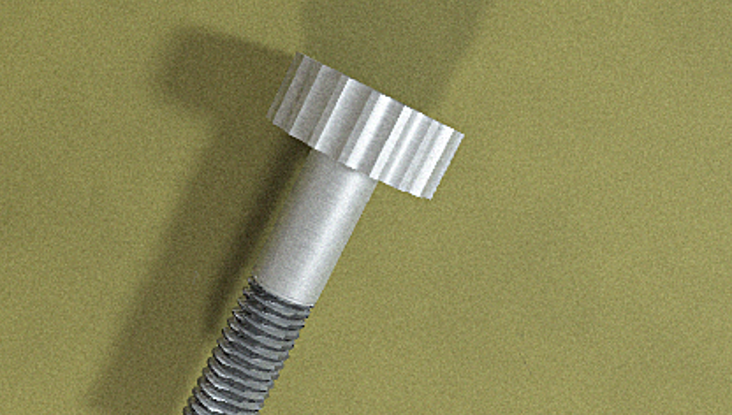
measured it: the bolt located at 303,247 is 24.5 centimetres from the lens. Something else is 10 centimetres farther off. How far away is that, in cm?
34.5 centimetres.
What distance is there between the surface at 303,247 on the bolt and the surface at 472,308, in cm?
7.1 centimetres.
